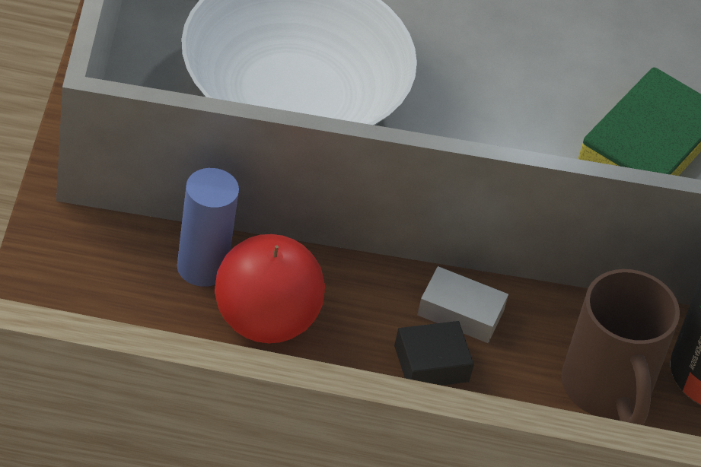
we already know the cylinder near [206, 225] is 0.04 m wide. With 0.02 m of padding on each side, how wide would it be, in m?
0.08 m
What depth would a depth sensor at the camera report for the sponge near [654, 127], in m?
2.13 m
